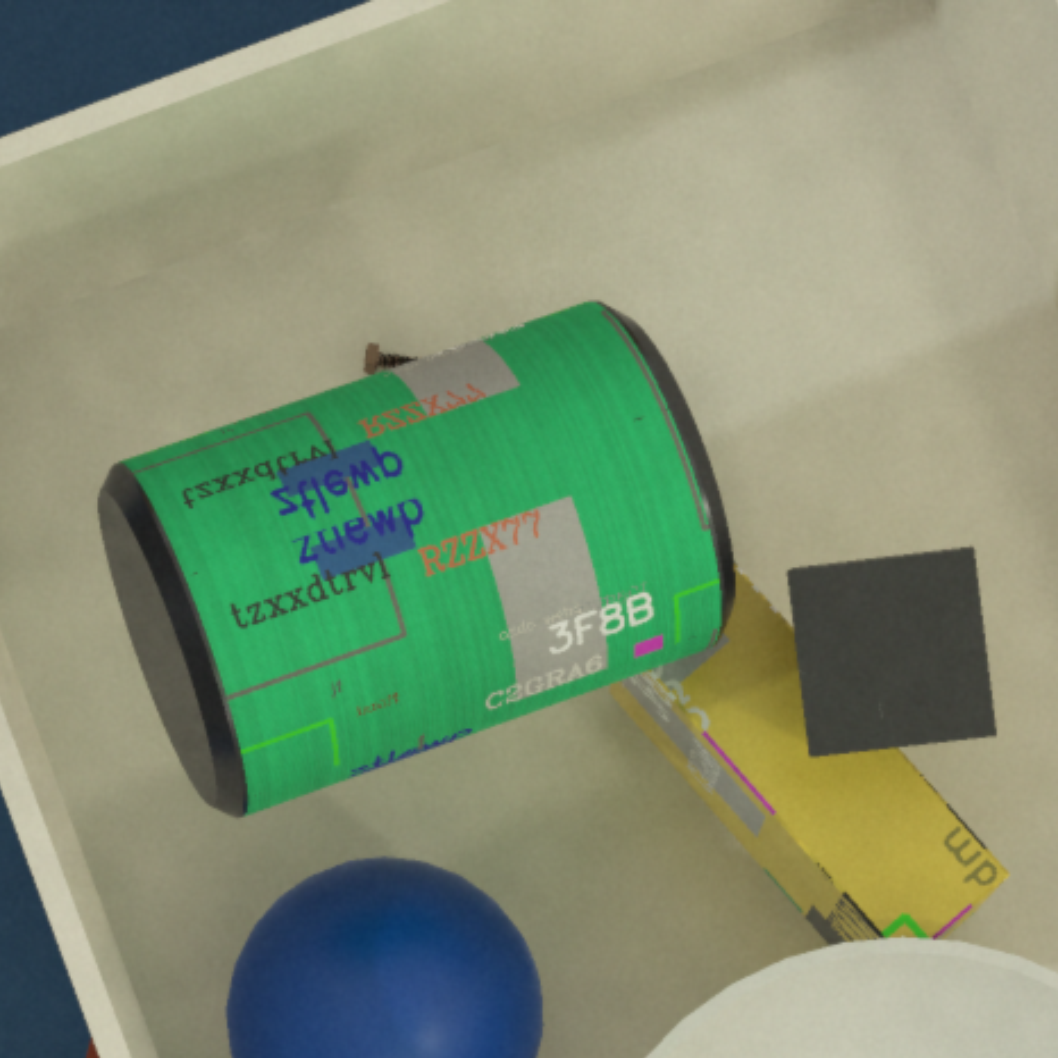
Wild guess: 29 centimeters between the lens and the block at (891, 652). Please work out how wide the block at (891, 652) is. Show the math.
Depth ≈ 88.8 cm
Endpoints: (797, 663), (984, 641)
Span in the image = √((984 − 797)² + (663 − 641)²) = 188 px
Focal length ≈ 4500 px
True span = depth × span in the image / focal length = 88.8 × 188 / 4500 = 3.7 cm
